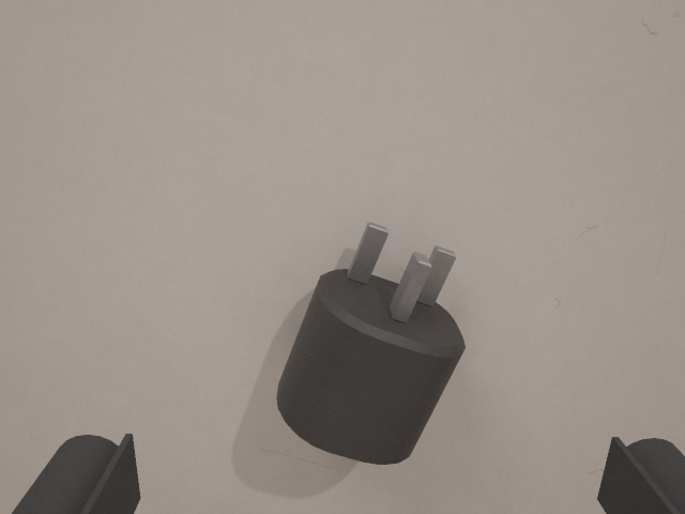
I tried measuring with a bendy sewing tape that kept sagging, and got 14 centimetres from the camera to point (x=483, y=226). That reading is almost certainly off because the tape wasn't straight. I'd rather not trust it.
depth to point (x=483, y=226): 16.5 centimetres
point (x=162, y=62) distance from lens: 14.5 centimetres
